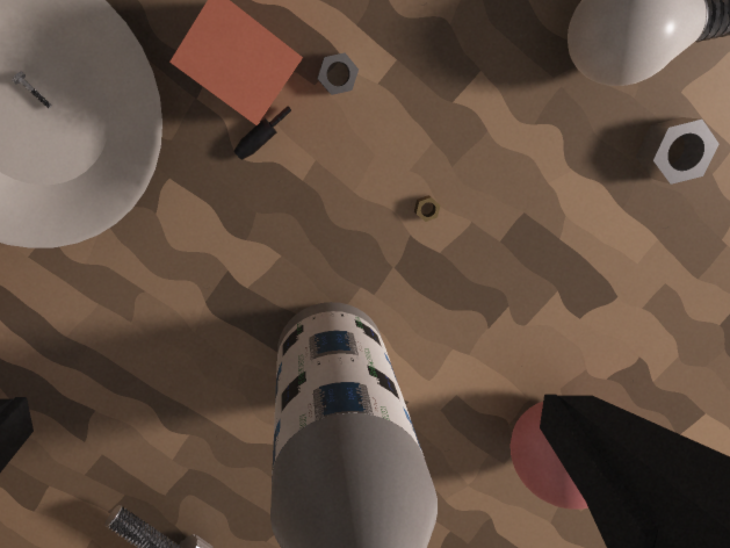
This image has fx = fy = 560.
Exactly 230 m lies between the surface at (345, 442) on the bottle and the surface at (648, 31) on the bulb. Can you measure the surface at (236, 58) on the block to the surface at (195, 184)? 88 mm.
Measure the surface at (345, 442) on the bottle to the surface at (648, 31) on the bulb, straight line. About 229 mm, going by the photo. Is 230 m a typo?
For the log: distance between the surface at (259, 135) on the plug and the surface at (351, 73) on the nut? 58 mm.
